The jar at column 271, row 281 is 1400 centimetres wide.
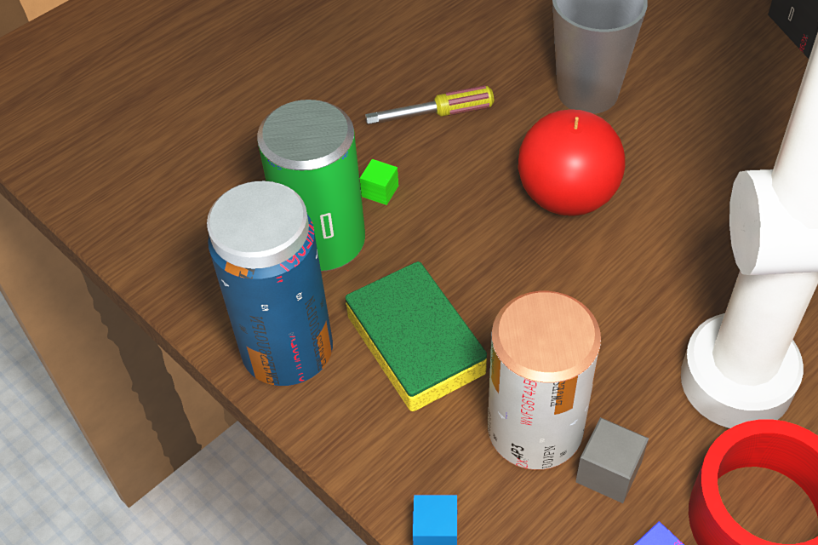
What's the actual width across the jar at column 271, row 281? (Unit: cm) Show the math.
1400 centimetres can't be right, so I'll go by the picture.
Depth: about 69.5 cm
Edge pixels: (223, 297), (320, 268)
Size in the image = sqrt((320 - 223)^2 + (297 - 268)^2) = 101 px
Focal length: about 1100 px
Actual size = depth * size in the image / focal length = 69.5 * 101 / 1100 = 6.4 cm
